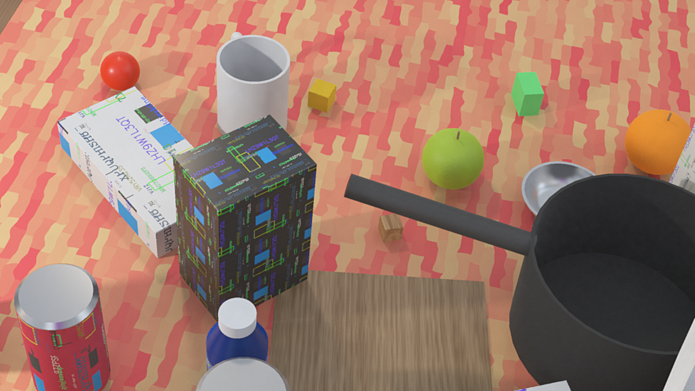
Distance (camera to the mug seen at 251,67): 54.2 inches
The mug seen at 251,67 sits 54.2 inches from the camera.
